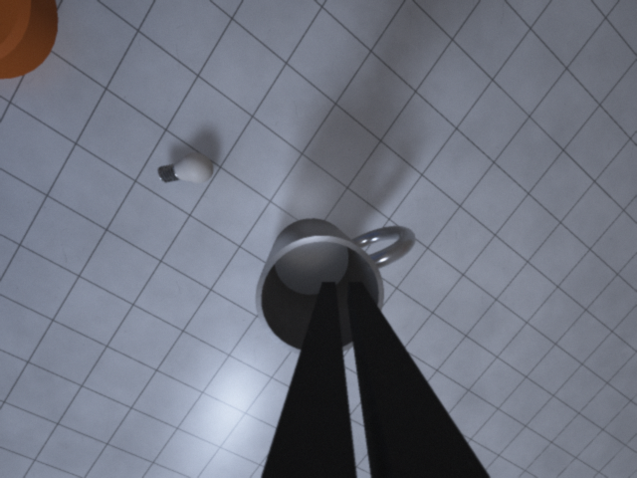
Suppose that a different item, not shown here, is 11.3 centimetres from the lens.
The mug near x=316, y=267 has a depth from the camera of 20.8 centimetres.
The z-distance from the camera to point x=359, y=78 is 18.6 centimetres.
